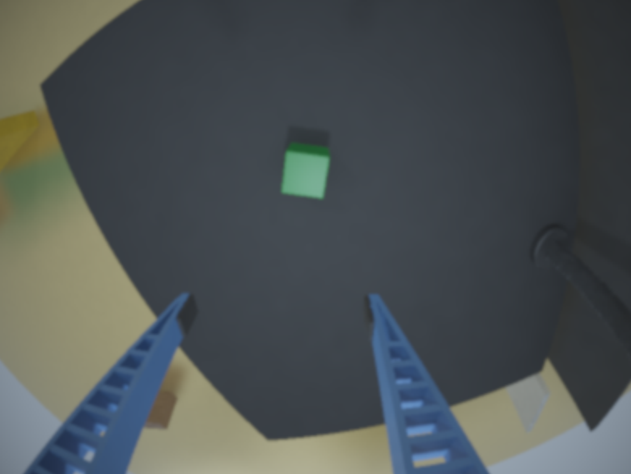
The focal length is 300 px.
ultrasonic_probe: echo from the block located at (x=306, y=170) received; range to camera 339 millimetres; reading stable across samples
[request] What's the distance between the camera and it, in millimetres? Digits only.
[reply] 339
